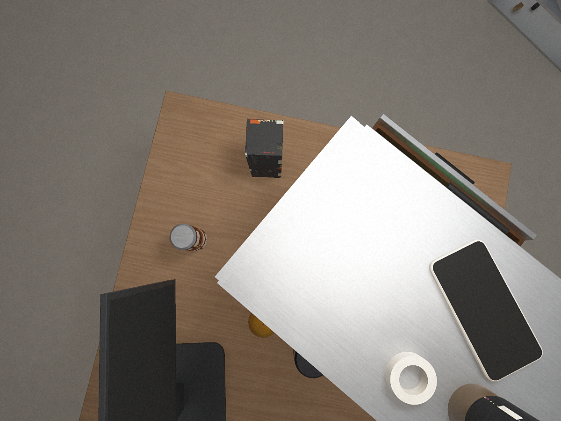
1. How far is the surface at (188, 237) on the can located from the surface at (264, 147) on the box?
23.5 cm
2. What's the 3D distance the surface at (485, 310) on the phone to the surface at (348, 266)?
16.5 cm
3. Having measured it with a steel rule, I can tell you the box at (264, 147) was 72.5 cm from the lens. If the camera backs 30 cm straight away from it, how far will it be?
102.5 cm
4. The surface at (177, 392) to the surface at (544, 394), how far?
64.8 cm
